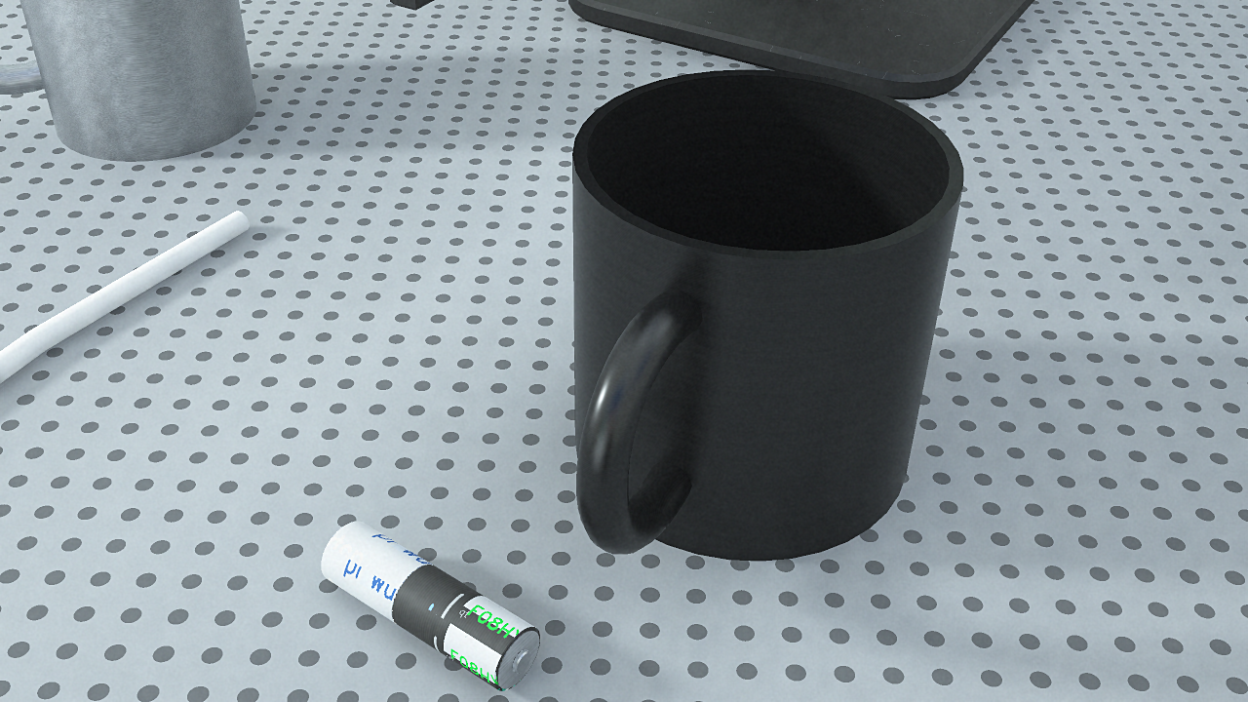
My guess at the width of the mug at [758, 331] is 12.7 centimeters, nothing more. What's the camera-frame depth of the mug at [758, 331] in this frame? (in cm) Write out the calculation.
Real size ~ 7.8 cm
Edge pixels: (574, 315), (937, 315)
Size in pixels = 937 - 574 = 363 px
Focal length ~ 1300 px
Depth = focal length * real size / size in pixels = 1300 * 7.8 / 363 = 27.9 cm
